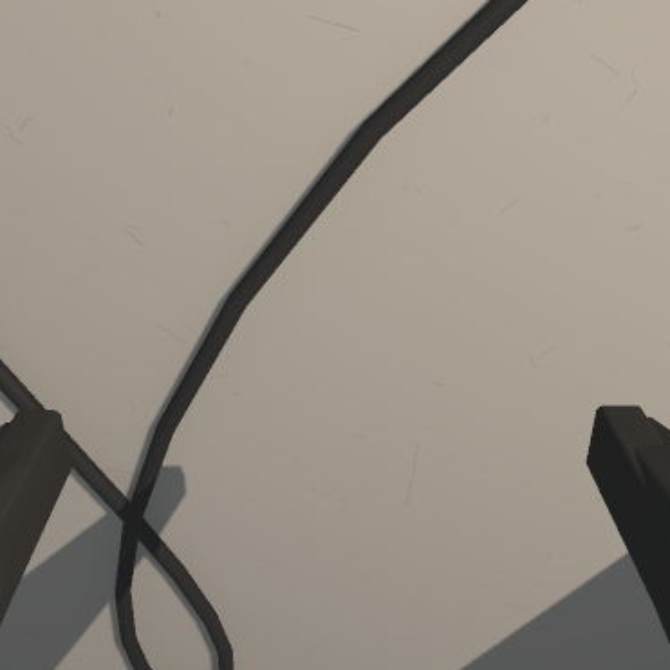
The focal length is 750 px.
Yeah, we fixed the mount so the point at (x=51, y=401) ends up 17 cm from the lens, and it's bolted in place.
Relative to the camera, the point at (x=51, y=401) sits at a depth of 17 cm.
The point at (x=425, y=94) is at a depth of 12.9 cm.
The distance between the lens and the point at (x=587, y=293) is 15.6 cm.
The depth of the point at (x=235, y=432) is 17.5 cm.
